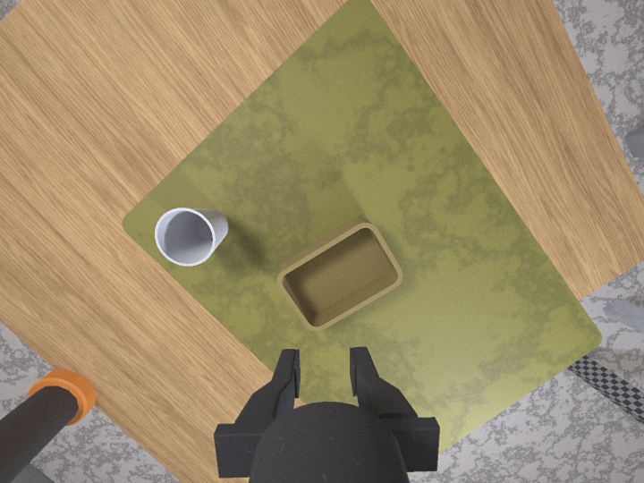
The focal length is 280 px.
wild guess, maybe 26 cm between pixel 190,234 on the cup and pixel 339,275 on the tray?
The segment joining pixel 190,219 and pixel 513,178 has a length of 45.6 cm.
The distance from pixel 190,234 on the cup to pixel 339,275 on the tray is 21.8 cm.
